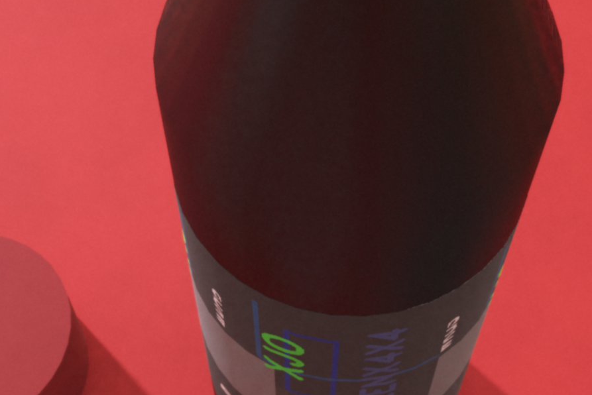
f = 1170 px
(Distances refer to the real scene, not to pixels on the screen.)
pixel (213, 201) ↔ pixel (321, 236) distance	2 cm
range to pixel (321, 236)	20 cm
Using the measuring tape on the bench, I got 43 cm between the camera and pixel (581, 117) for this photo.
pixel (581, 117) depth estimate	43 cm
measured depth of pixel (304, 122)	19 cm
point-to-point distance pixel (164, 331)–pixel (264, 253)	18 cm
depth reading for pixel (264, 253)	21 cm
